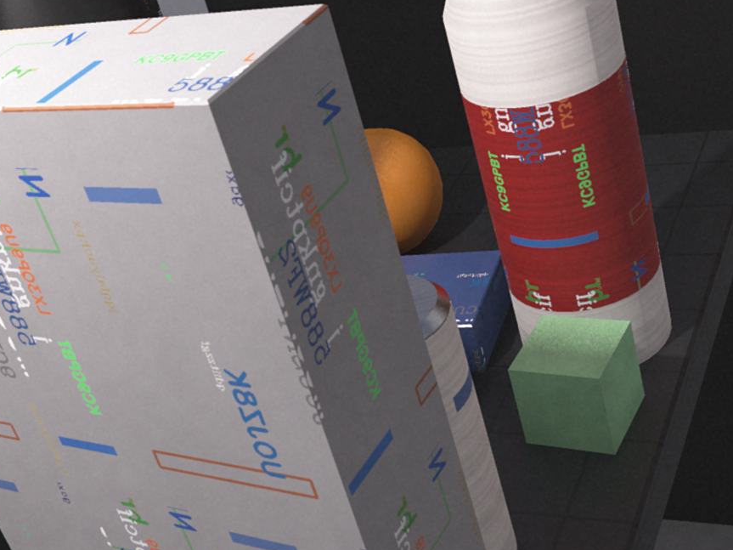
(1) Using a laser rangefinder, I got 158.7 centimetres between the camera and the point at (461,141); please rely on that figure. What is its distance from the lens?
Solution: 158.7 centimetres
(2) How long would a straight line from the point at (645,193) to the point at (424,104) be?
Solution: 86.3 centimetres
